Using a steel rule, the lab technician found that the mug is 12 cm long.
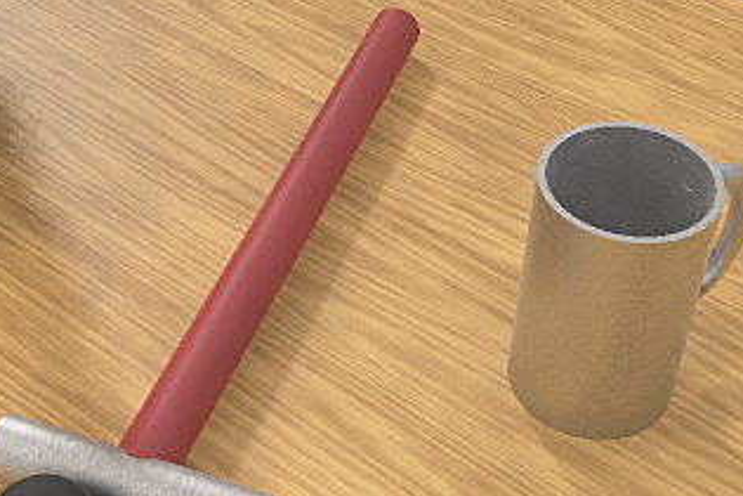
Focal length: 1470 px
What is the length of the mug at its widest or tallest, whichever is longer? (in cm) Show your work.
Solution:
True span = 12.0 cm (as stated)
No estimate is needed, so the answer is 12.0 cm.
